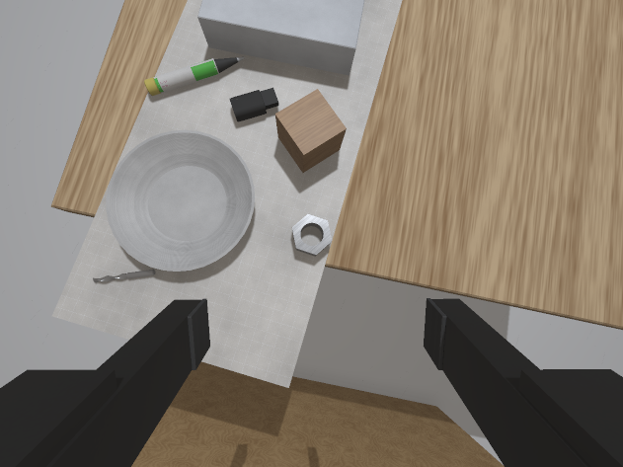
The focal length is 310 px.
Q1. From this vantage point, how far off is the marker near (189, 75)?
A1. roughly 35 centimetres

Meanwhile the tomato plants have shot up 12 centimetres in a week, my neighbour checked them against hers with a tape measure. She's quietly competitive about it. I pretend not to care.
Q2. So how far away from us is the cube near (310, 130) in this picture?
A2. roughly 31 centimetres

